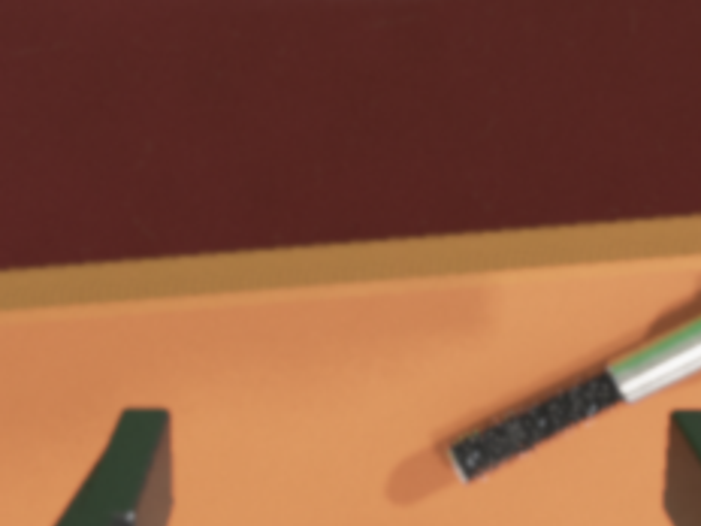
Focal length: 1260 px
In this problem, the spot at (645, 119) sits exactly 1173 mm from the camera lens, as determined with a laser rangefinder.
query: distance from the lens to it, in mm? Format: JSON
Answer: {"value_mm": 1173}
